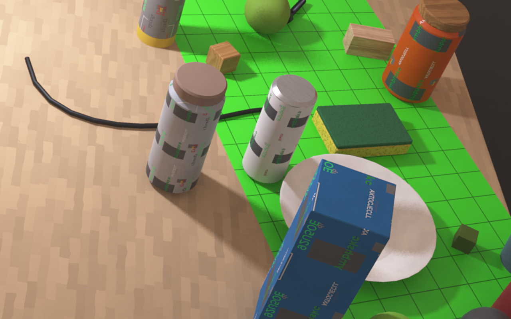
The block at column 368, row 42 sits 132cm from the camera.
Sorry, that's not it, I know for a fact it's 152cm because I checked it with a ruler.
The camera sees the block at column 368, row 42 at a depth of 152cm.
